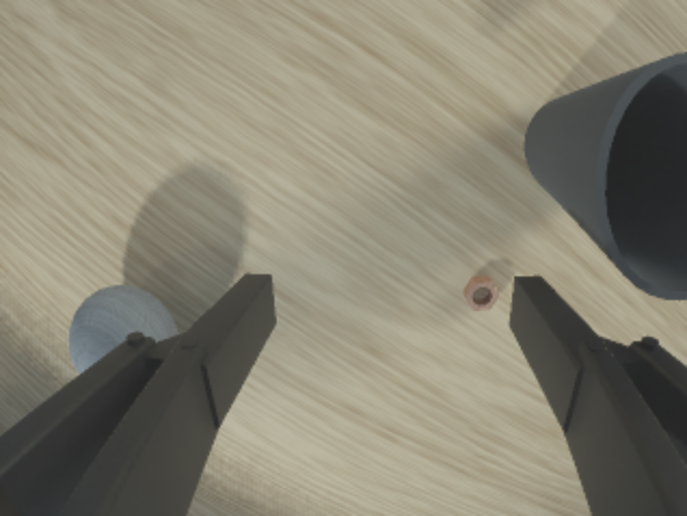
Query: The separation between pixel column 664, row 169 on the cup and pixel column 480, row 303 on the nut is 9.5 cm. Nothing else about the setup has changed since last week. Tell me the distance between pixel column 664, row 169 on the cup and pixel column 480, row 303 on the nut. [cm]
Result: 9.5
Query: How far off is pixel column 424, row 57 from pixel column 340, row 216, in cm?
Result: 7.4
